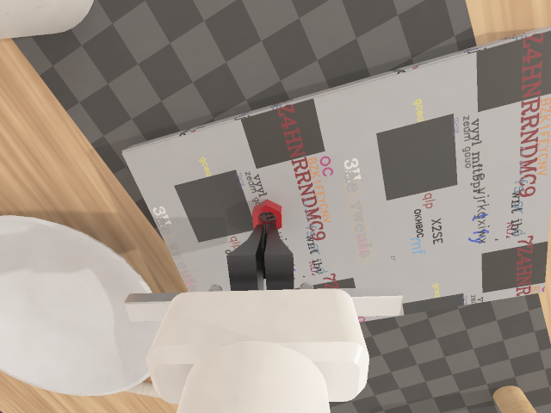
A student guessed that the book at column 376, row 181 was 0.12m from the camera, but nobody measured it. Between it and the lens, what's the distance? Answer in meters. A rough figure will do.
0.17m

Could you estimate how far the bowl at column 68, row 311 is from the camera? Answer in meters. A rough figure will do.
0.24m

